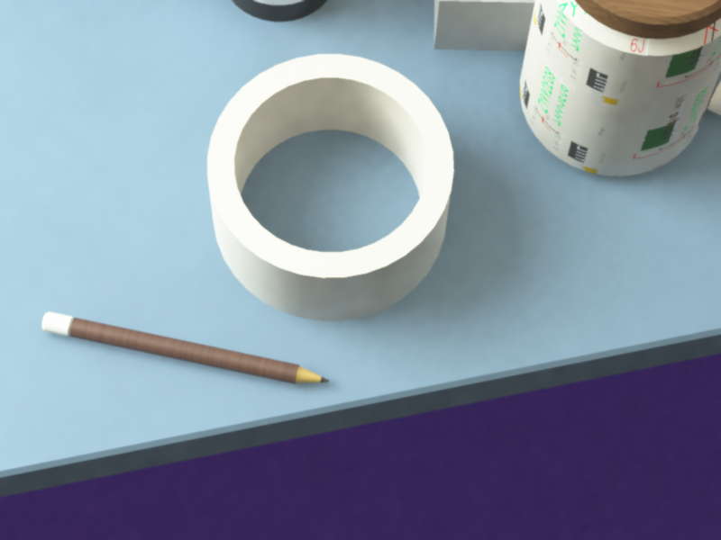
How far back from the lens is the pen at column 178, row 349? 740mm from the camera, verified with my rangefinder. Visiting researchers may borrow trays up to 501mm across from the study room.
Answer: 740mm.
